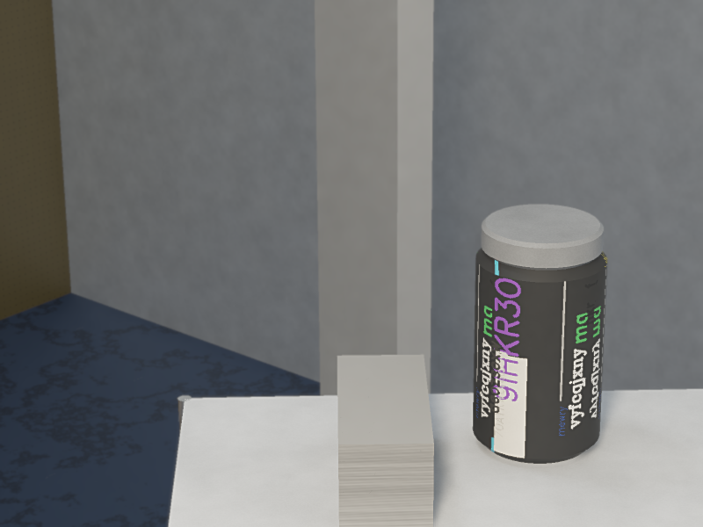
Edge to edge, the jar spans 7 cm.
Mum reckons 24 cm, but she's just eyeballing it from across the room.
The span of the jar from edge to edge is 7 cm.
